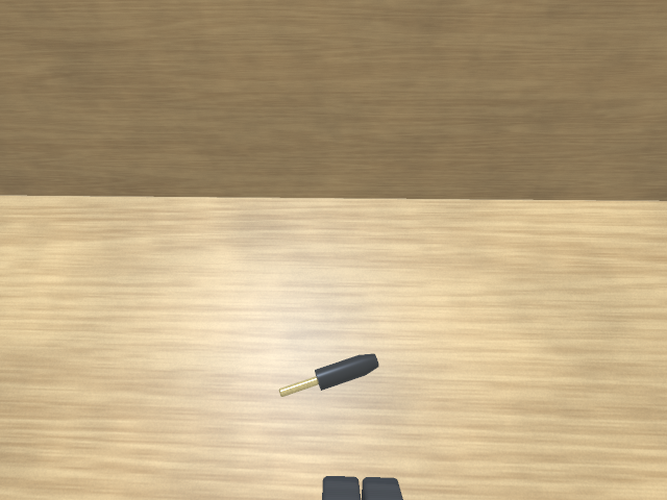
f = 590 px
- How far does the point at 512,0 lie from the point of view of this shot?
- 496 mm
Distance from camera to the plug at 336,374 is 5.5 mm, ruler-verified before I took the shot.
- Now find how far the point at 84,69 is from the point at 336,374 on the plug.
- 460 mm
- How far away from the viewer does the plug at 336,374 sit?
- It looks closer to 265 mm, so I'd double-check that 5.5 mm.
